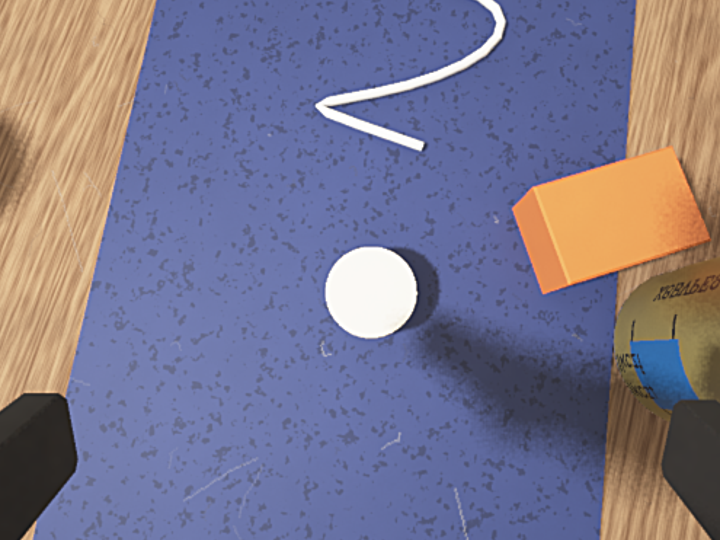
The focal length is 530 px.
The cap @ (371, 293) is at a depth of 21 centimetres.
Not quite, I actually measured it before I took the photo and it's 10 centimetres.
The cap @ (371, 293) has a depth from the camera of 10 centimetres.
